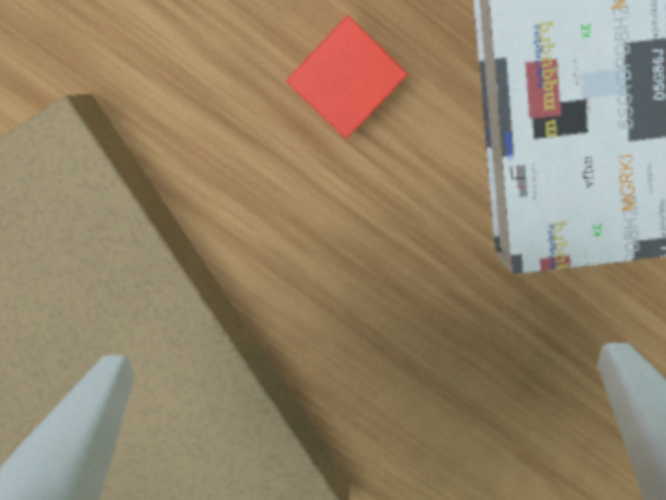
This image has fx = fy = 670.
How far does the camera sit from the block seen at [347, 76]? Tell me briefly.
It's roughly 23.6 centimetres from the lens.
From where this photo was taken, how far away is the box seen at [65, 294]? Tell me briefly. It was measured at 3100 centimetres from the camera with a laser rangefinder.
That 3100 centimetres doesn't fit this picture. I'd estimate 25.5 centimetres.
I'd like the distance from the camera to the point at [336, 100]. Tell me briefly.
23.9 centimetres from the camera.
